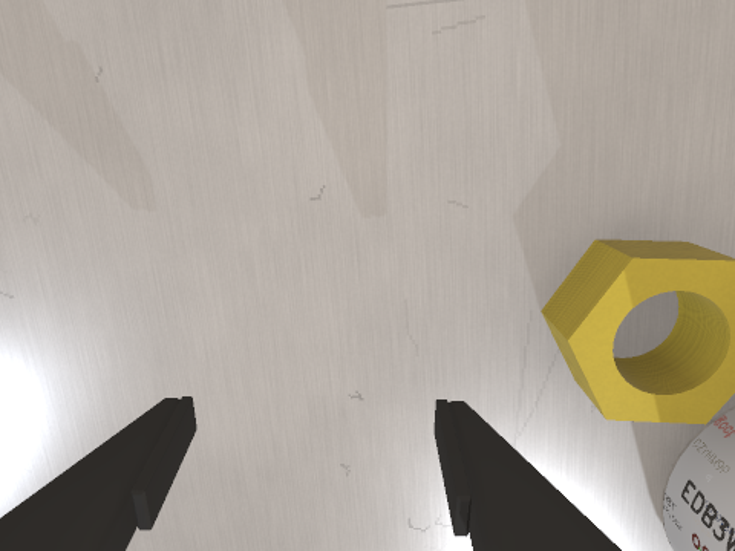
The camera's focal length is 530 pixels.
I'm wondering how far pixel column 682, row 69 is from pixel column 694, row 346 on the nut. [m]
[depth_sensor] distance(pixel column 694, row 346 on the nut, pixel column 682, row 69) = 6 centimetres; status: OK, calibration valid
0.06 metres
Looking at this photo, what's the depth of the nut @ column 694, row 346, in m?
0.122 metres
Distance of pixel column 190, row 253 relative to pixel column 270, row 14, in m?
0.057 metres
